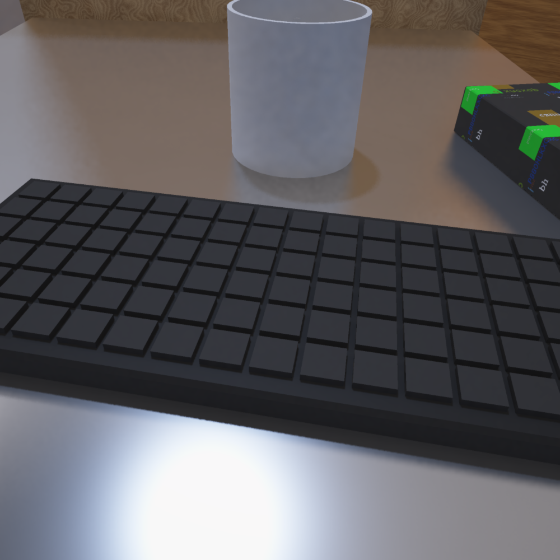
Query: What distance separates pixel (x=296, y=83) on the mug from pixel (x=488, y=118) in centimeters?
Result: 15.5 centimeters.
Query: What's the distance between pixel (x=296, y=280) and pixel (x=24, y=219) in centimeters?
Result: 14.9 centimeters.
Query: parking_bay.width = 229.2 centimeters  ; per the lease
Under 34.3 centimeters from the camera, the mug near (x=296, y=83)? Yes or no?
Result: Yes.
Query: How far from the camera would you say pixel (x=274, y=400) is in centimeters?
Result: 17.2 centimeters.
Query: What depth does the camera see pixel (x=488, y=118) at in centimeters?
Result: 35.2 centimeters.
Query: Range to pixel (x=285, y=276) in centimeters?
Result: 22.2 centimeters.
